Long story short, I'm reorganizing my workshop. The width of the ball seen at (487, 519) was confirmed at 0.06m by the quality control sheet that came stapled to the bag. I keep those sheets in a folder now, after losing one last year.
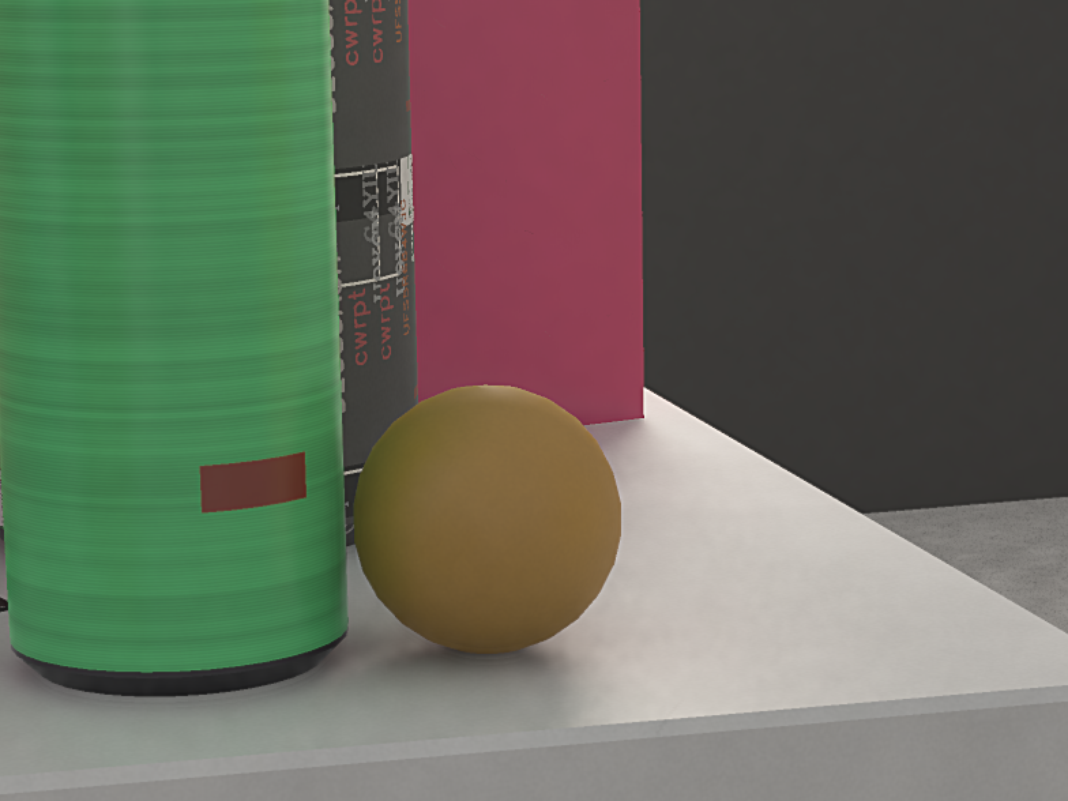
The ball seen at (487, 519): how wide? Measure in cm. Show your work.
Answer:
Actual size = 6.0 cm (from the question)
There's nothing to calculate: the width is 6.0 cm.
